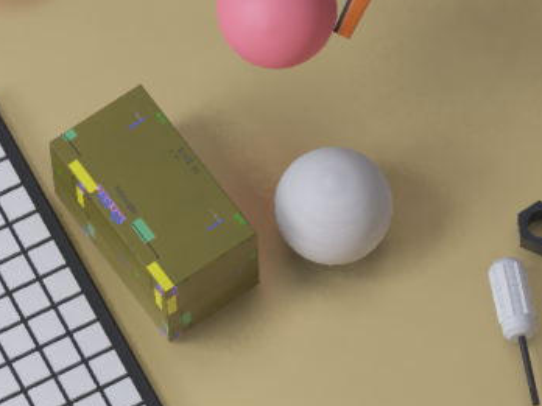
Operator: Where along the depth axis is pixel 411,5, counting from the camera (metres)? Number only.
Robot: 3.4
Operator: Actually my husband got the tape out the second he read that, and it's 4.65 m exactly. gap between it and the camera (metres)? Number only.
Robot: 4.65
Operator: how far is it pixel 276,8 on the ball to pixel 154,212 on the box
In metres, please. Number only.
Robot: 0.2
